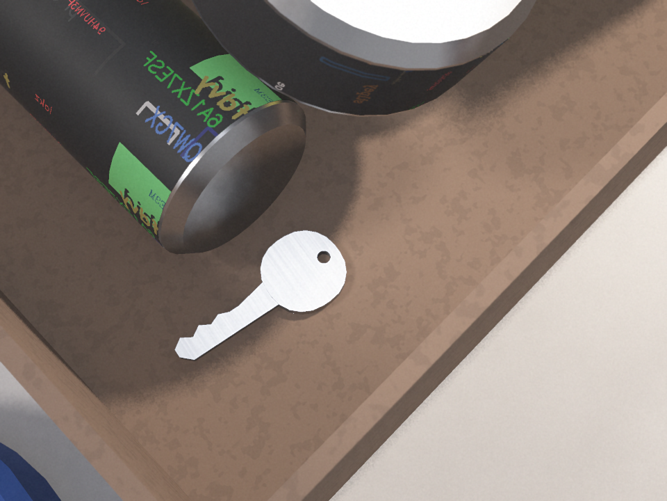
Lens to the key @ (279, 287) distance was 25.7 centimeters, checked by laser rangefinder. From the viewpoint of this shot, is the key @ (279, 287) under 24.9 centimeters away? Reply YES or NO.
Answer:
NO.
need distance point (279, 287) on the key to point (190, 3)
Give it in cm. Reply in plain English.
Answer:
The direct distance between point (279, 287) on the key and point (190, 3) works out to 11.3 centimeters.
